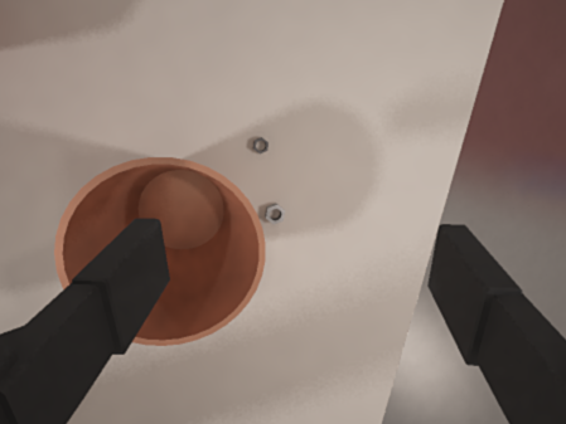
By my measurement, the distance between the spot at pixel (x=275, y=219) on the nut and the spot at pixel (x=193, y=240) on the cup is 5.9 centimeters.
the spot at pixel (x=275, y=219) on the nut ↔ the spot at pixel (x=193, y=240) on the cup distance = 5.9 centimeters
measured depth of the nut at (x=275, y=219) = 26.5 centimeters
